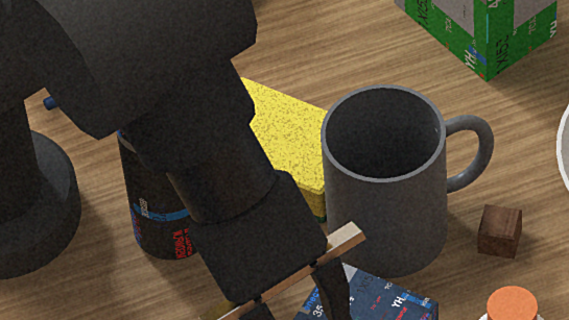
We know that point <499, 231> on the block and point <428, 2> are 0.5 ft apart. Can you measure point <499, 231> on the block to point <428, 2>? 0.5 ft
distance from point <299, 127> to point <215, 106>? approx. 1.2 ft
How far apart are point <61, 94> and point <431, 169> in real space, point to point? approx. 1.1 ft
